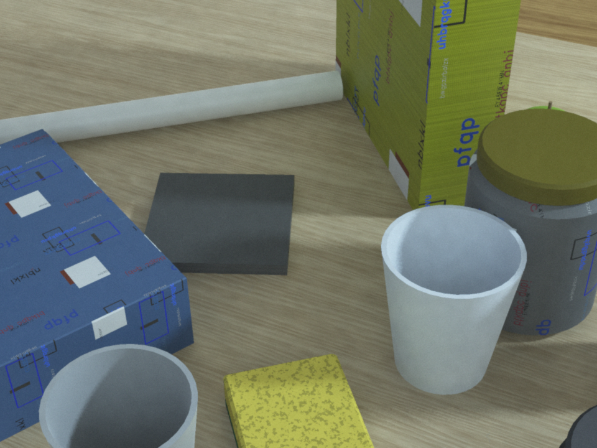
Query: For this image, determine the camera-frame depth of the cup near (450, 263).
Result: In camera coordinates, the cup near (450, 263) has a depth of 0.596 m.
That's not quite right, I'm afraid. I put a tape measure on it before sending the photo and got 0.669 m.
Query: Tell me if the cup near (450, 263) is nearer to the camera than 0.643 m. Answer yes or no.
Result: No.
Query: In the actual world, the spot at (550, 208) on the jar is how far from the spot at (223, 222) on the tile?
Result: The direct distance between the spot at (550, 208) on the jar and the spot at (223, 222) on the tile works out to 0.269 m.
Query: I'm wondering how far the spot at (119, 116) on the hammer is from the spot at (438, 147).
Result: The direct distance between the spot at (119, 116) on the hammer and the spot at (438, 147) works out to 0.298 m.
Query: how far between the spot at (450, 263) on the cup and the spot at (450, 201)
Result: The distance from the spot at (450, 263) on the cup to the spot at (450, 201) is 0.136 m.
